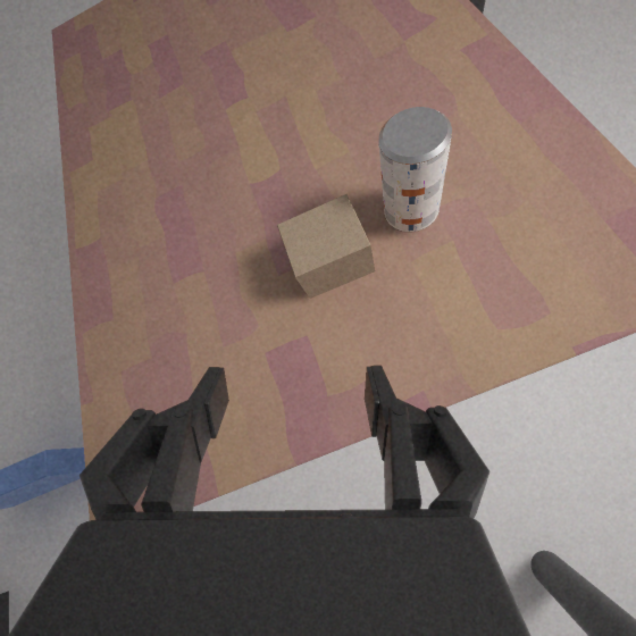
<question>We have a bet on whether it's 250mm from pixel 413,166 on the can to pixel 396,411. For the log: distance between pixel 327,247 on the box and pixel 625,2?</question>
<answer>2209mm</answer>
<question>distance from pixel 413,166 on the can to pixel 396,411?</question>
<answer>261mm</answer>
